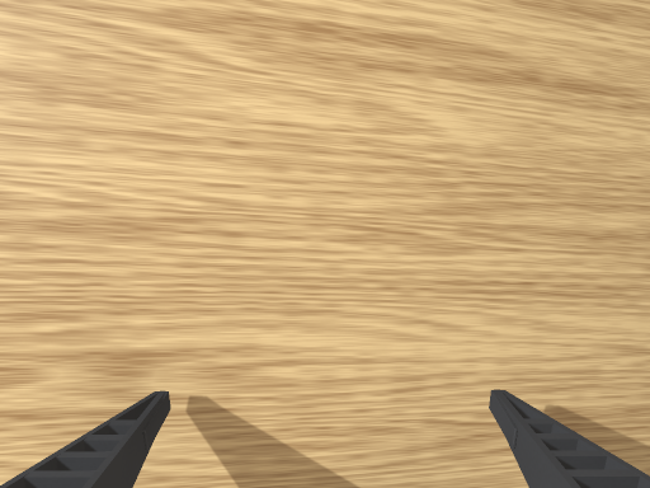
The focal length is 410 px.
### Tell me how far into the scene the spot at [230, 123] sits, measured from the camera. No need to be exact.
14 cm

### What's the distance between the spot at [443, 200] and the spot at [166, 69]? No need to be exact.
11 cm

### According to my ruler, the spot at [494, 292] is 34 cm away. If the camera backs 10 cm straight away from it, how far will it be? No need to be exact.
44 cm

